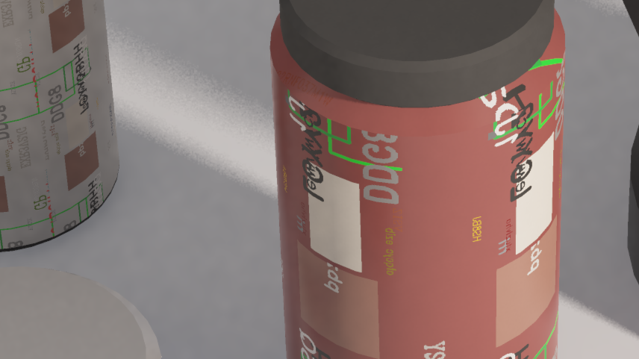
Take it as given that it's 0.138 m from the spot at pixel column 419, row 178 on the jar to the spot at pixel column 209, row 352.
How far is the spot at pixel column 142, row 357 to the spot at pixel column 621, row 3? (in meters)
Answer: 0.247
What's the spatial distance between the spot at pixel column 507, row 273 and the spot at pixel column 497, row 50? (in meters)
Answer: 0.074
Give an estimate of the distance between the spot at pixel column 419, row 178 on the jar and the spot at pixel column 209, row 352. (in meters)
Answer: 0.138
